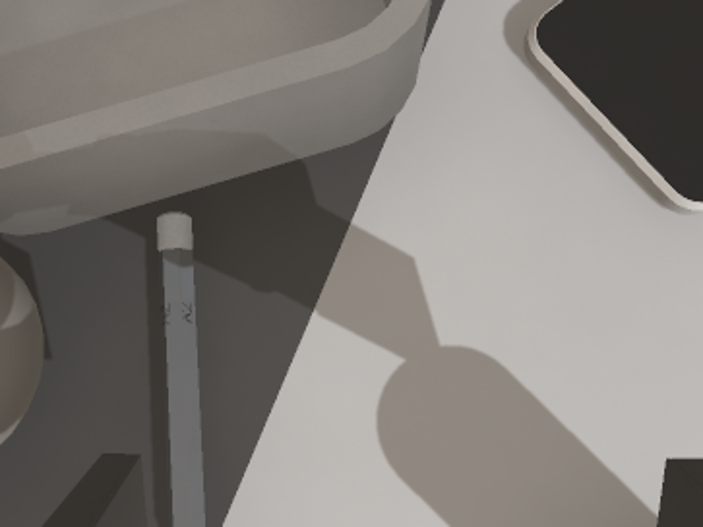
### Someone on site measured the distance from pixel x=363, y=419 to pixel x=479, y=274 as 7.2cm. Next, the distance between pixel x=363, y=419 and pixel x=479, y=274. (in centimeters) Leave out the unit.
7.2

